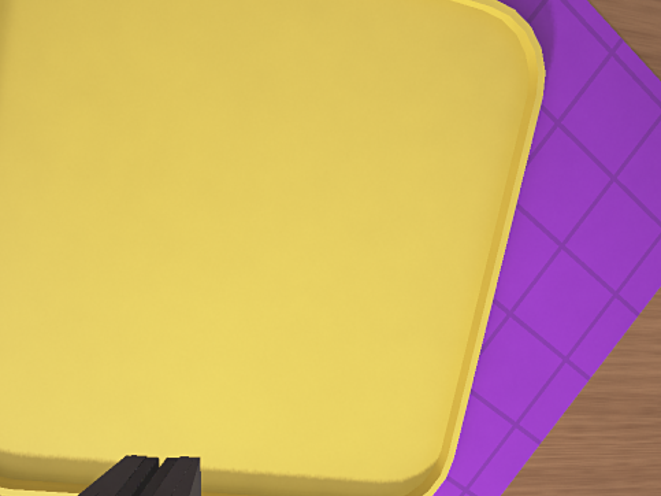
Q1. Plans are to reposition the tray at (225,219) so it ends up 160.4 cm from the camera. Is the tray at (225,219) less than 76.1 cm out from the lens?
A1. yes

